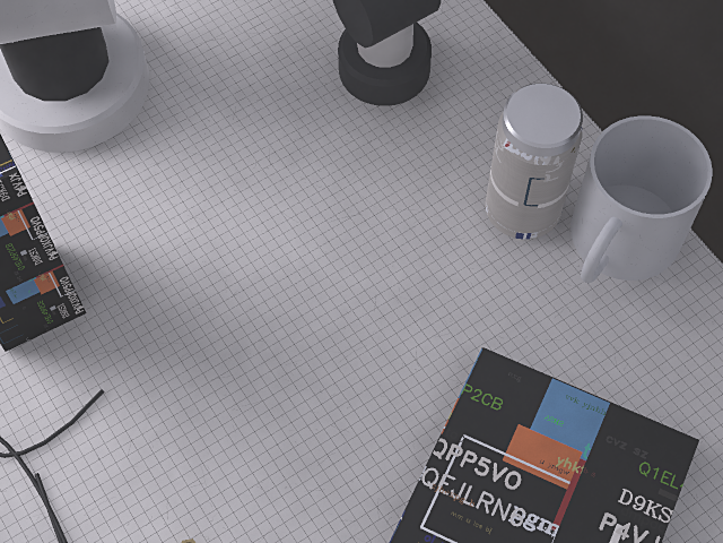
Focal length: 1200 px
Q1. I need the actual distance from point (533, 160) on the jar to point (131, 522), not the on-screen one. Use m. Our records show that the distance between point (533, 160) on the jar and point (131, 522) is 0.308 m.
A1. According to the information above, 0.308 m.

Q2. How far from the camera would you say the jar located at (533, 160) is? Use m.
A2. That's 0.686 m.

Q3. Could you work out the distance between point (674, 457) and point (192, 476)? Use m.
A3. 0.276 m

